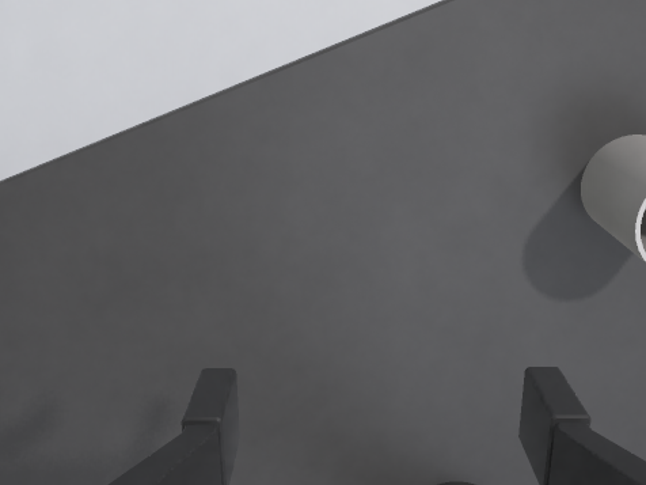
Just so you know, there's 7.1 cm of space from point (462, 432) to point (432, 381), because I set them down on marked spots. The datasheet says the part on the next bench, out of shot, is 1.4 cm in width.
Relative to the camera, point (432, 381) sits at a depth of 68.4 cm.
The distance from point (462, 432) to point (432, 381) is 7.1 cm.
